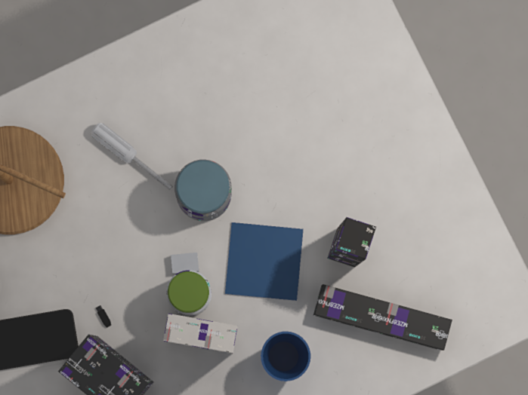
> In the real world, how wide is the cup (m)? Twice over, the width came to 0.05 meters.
0.05 meters
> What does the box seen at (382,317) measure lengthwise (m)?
0.14 meters
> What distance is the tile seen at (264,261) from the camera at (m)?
1.78 meters
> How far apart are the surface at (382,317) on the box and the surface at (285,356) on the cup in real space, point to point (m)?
0.11 meters
